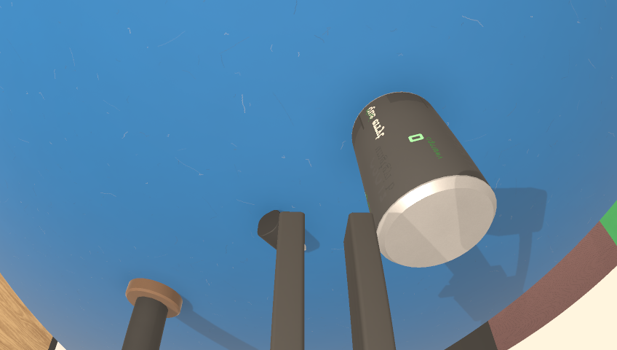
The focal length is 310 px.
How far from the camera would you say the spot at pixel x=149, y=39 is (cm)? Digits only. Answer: 18.9
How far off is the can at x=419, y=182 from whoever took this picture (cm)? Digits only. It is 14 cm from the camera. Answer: 14
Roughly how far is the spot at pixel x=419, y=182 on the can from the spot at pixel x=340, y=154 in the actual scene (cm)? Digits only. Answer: 11.8
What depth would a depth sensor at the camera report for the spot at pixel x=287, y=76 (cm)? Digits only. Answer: 20.9
